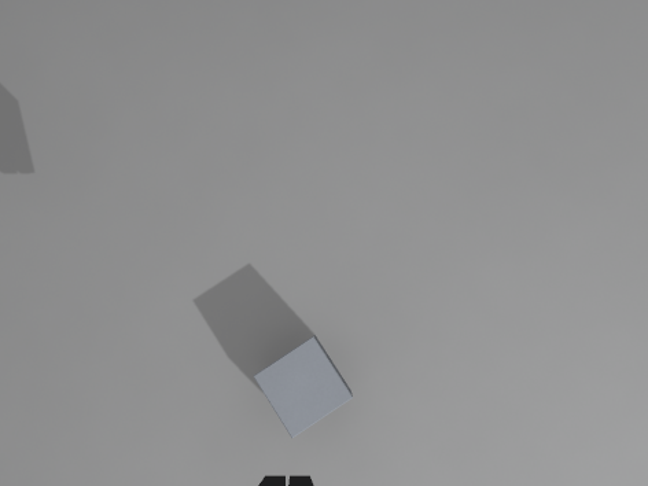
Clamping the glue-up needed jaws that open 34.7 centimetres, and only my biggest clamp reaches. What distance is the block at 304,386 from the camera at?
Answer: About 19.8 centimetres
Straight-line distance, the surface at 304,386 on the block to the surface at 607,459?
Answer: About 10.8 centimetres
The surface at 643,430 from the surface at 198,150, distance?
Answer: About 18.5 centimetres
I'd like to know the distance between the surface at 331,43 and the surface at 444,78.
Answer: About 4.4 centimetres
